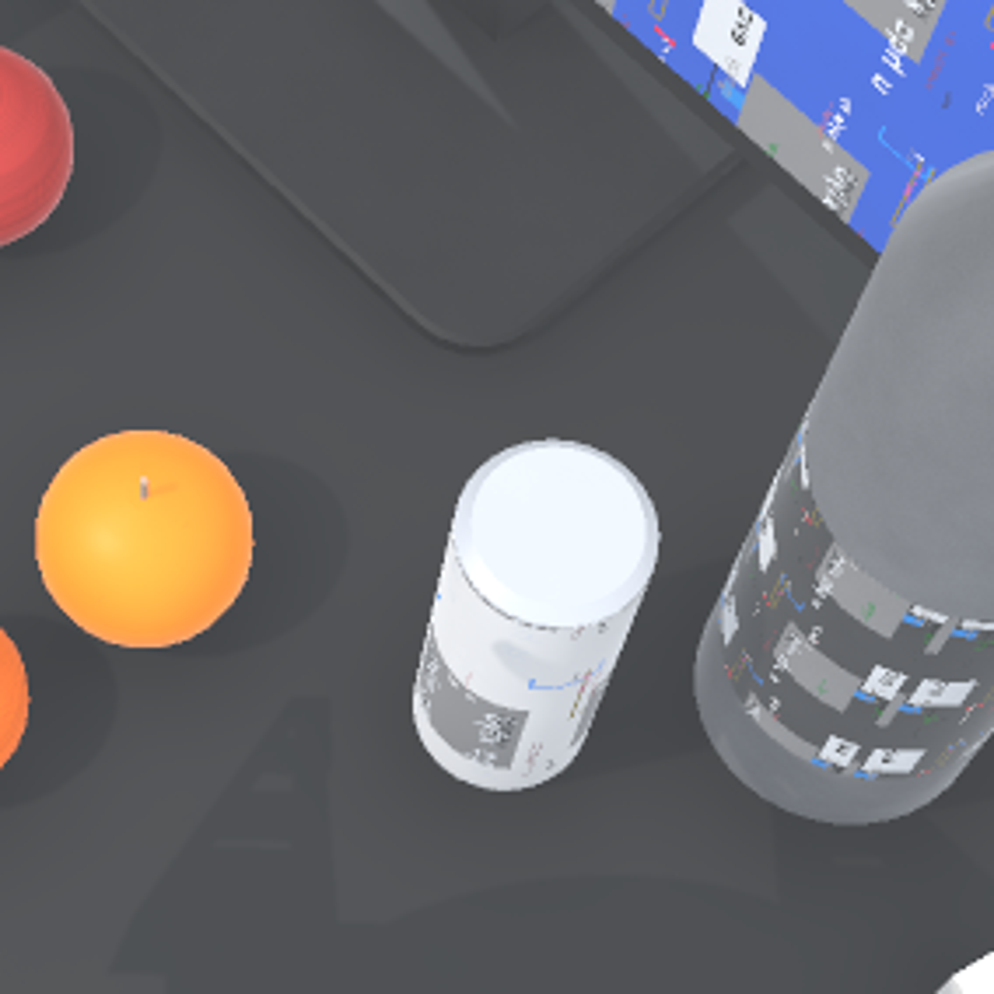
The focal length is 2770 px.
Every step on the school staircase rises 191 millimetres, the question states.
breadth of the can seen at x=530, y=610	50 millimetres
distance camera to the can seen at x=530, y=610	706 millimetres
